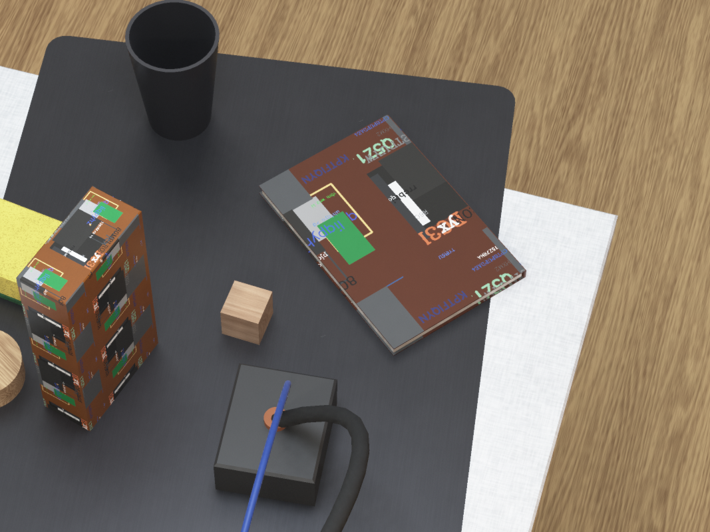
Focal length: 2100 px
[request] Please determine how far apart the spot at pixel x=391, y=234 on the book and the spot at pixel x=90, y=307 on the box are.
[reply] 0.29 m.
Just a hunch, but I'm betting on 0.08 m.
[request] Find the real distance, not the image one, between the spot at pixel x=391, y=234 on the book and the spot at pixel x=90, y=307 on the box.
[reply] 0.29 m.
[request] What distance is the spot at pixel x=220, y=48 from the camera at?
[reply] 2.76 m.
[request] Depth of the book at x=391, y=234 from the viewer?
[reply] 1.63 m.
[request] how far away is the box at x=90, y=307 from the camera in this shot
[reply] 1.44 m.
